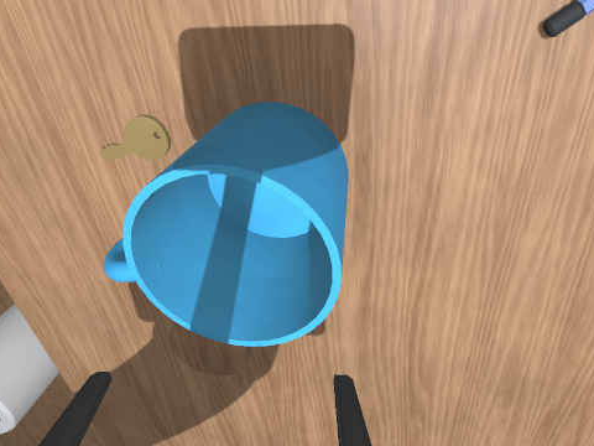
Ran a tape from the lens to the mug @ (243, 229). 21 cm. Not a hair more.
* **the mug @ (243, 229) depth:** 21 cm
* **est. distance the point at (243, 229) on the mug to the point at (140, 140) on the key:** 7 cm
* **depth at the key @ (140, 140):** 19 cm
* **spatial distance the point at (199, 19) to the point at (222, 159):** 9 cm
